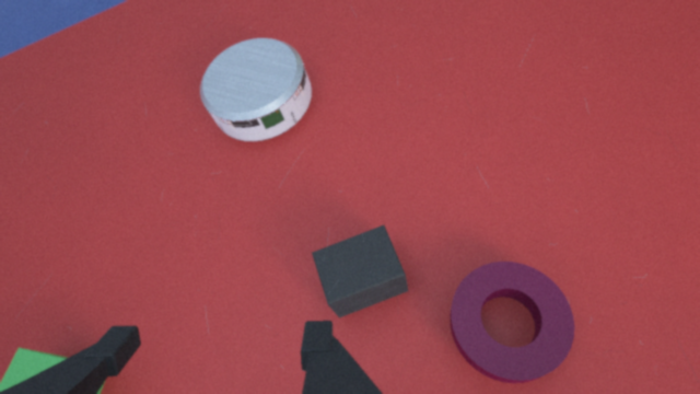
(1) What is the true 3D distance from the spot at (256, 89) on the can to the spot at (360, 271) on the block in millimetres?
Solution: 168
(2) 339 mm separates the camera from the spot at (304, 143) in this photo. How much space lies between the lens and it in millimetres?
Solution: 339
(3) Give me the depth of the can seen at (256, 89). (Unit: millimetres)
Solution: 327
